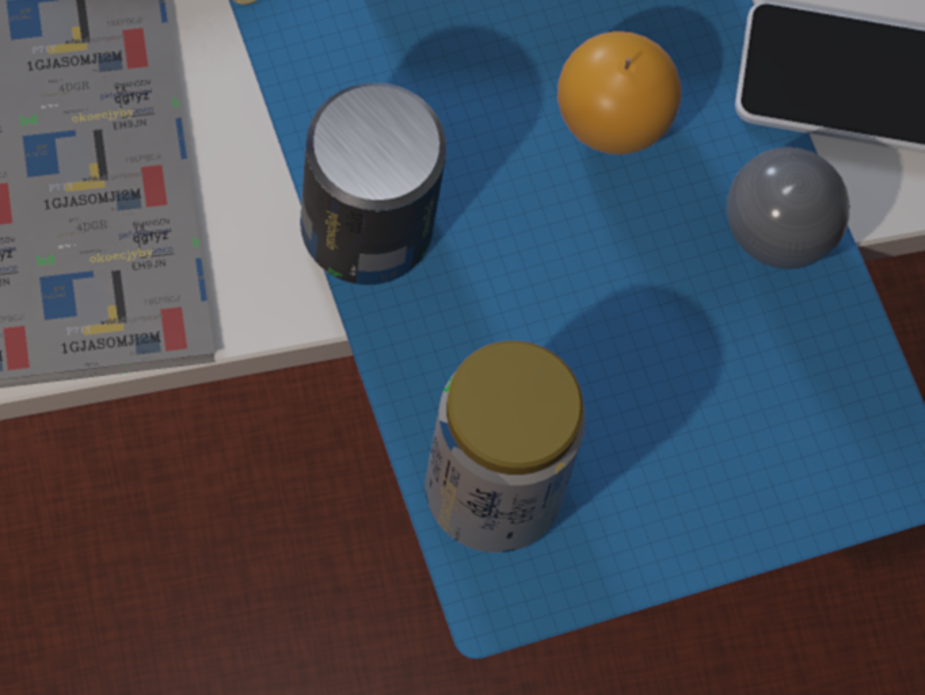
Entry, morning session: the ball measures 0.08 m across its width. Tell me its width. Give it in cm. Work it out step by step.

Physical span = 8.0 cm, as given
Answer: 8.0 cm
